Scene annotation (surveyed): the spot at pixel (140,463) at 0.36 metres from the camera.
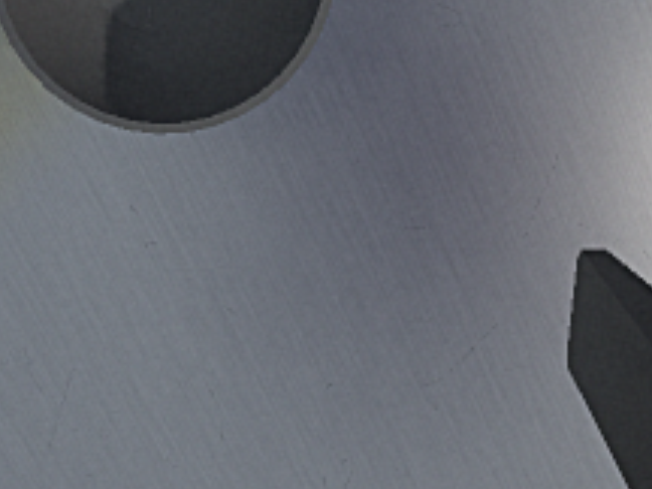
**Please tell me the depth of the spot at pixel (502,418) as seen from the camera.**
0.37 metres

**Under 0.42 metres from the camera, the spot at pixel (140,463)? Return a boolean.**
true

